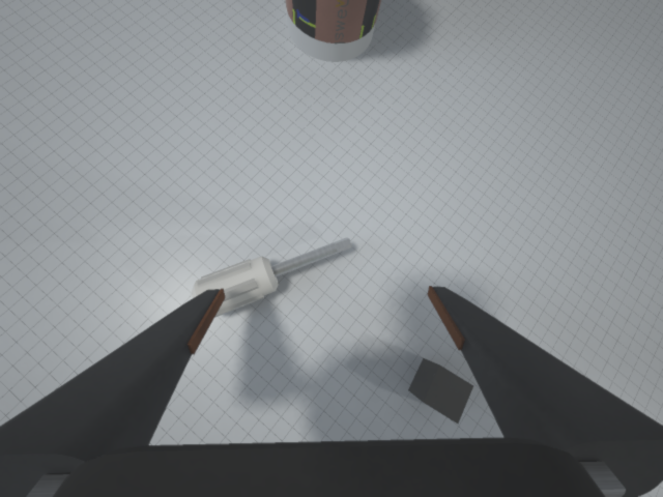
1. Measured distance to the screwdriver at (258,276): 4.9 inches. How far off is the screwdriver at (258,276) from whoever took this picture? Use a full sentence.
The depth of the screwdriver at (258,276) is 4.9 inches.
